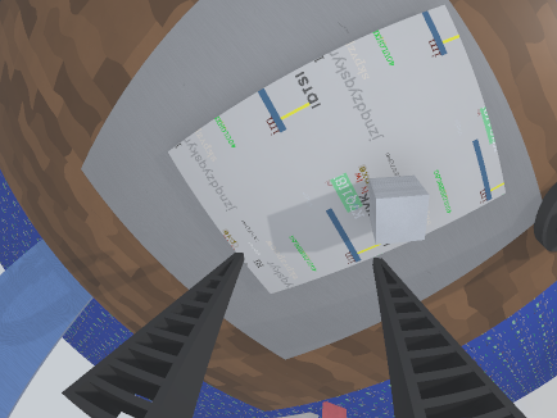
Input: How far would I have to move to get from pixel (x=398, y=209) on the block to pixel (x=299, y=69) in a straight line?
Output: approx. 0.118m
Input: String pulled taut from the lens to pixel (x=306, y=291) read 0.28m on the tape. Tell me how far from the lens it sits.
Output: 0.28m
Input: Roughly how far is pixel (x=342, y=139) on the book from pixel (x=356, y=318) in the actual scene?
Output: approx. 0.213m
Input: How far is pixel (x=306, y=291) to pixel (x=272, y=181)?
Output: approx. 0.133m
